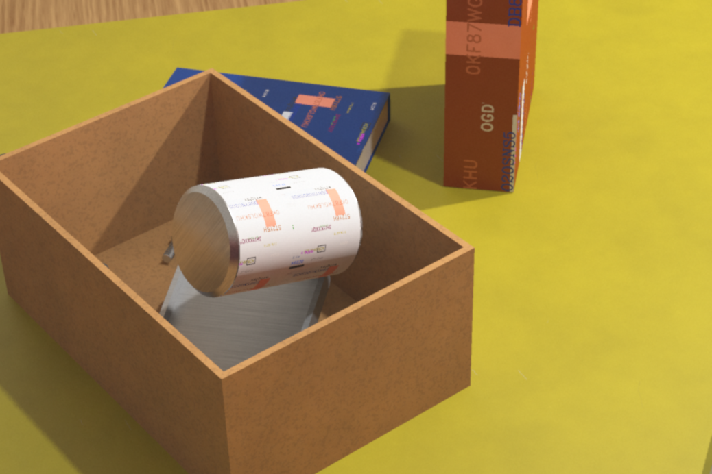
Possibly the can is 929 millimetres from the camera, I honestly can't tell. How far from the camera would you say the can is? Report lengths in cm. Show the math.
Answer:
Physical size ≈ 12.7 cm
Opposite edges: (174, 247), (360, 212)
Apparent size = √((360 − 174)² + (247 − 212)²) = 189 px
Focal length ≈ 1620 px
Distance = focal length × physical size ÷ apparent size = 1620 × 12.7 ÷ 189 = 108.9 cm
